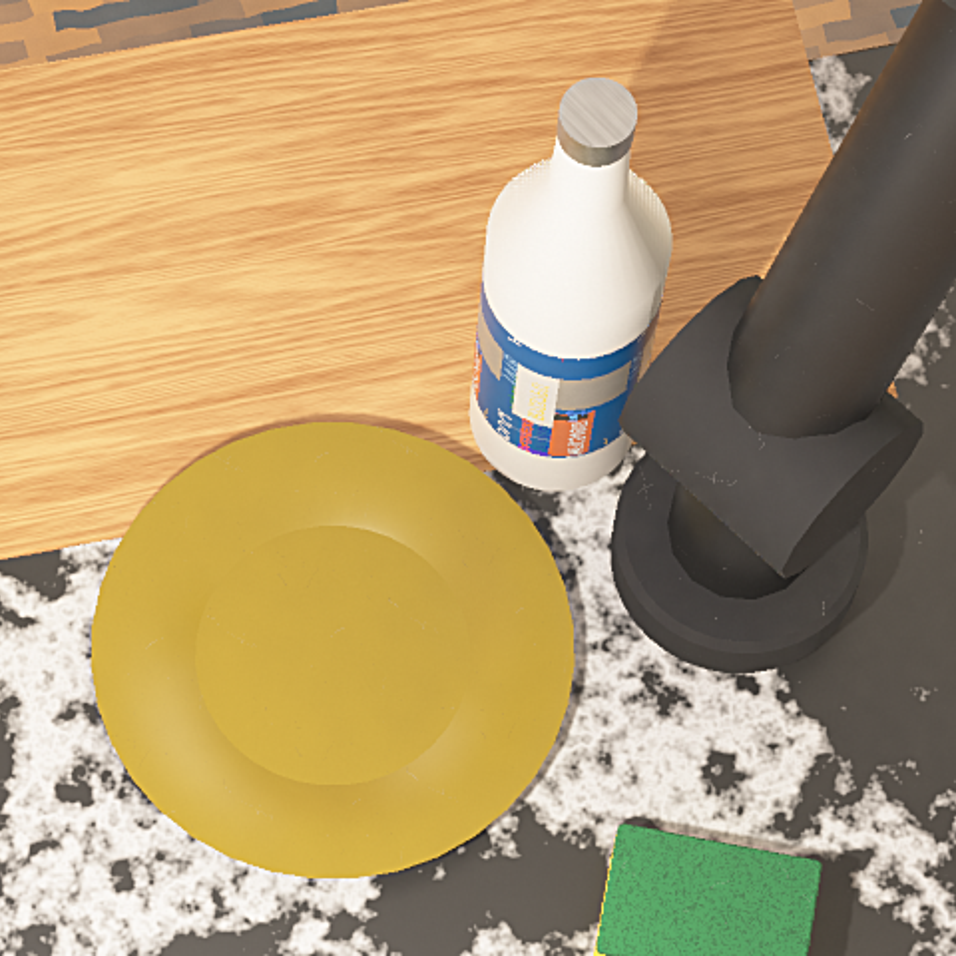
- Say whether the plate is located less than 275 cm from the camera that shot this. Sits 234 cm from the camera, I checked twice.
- yes
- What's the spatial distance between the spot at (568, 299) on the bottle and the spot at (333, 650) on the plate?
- 29 cm
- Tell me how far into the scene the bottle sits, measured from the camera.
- 215 cm
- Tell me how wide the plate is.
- 27 cm
